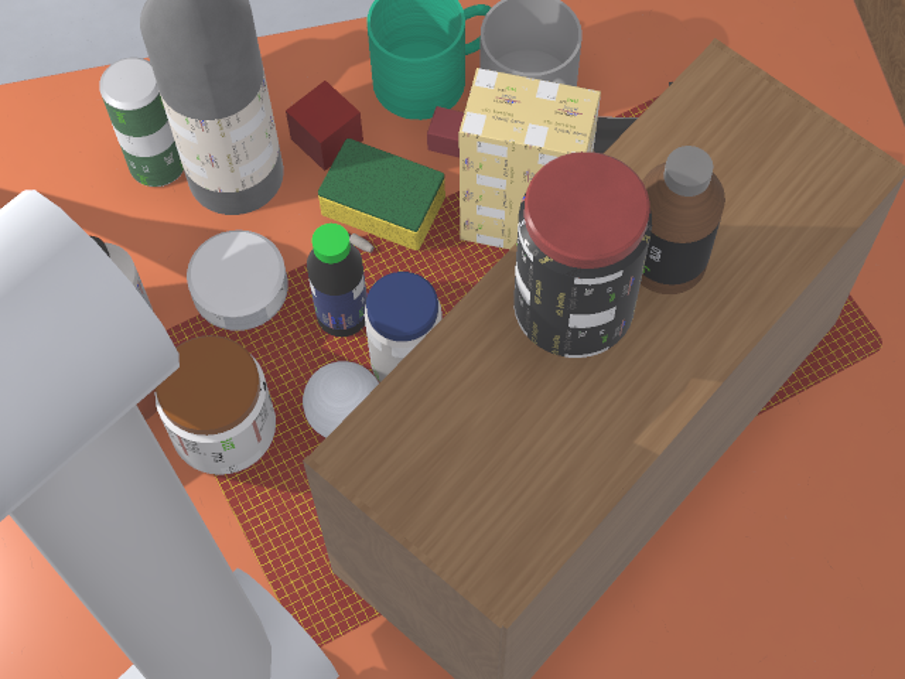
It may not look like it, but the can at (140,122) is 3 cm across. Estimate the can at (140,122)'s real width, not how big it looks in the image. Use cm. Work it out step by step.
Physical size ≈ 3.0 cm (as stated)
Answer: 3.0 cm
